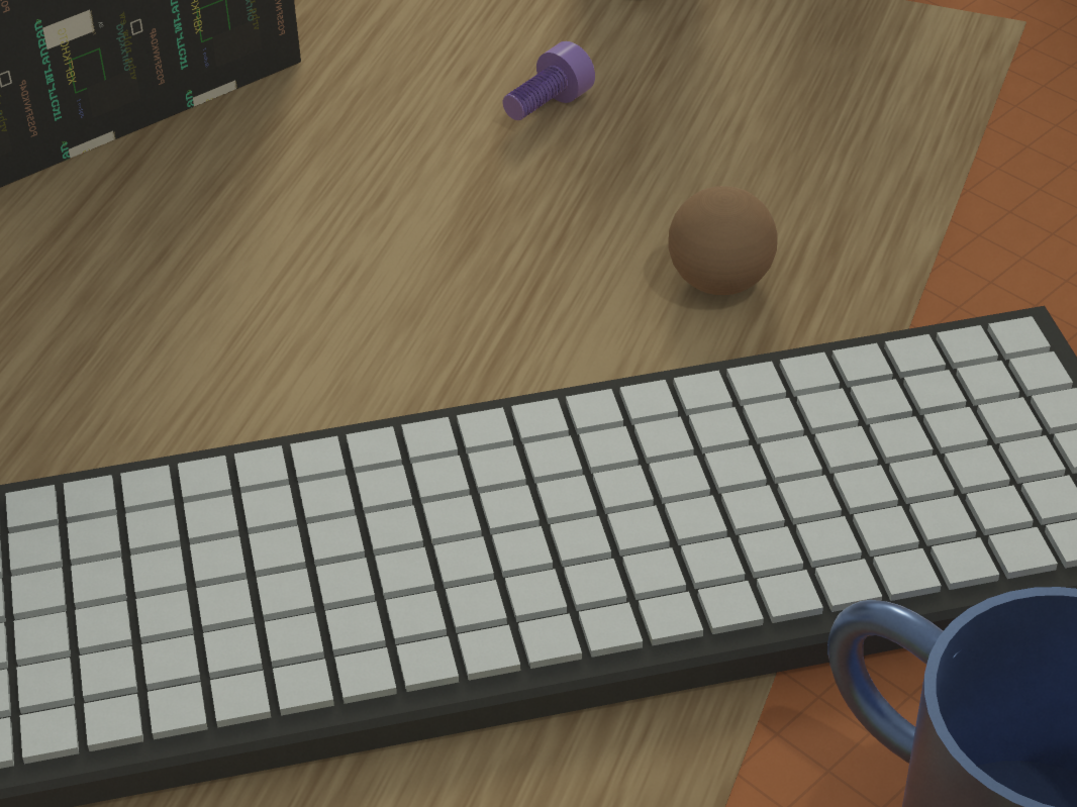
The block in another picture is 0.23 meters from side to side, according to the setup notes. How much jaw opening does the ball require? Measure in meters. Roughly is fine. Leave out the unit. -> 0.04
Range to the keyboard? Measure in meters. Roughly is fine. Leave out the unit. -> 0.66
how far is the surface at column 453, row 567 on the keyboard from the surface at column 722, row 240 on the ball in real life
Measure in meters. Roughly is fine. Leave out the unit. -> 0.17
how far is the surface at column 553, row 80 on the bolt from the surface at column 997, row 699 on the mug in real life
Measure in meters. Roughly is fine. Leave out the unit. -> 0.36
